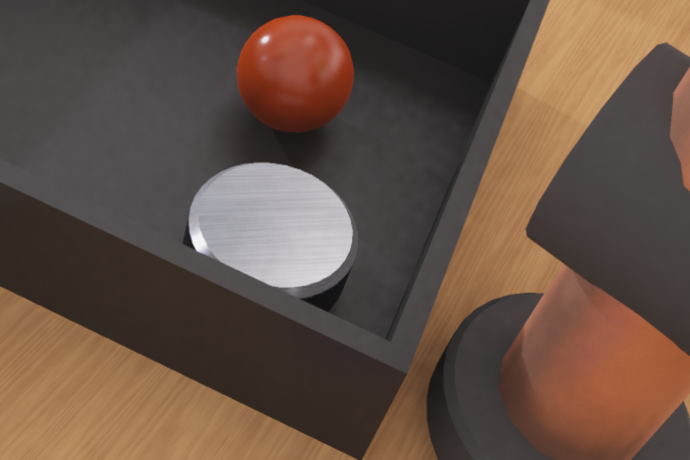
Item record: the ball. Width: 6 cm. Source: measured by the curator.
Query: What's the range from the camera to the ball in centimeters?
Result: 52.2 cm
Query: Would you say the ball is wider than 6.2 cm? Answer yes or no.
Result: No
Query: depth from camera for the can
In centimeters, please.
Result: 47.2 cm
